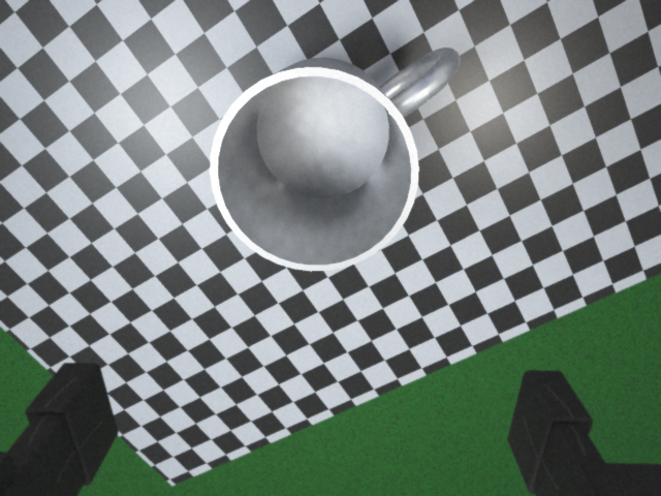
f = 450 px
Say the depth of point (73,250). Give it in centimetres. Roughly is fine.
32 cm
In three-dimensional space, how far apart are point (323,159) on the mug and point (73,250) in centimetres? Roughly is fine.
19 cm
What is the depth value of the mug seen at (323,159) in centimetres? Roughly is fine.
29 cm
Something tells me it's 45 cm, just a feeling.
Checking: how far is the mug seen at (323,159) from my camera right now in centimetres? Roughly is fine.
29 cm
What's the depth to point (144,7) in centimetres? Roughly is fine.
26 cm
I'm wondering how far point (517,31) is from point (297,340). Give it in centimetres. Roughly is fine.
25 cm
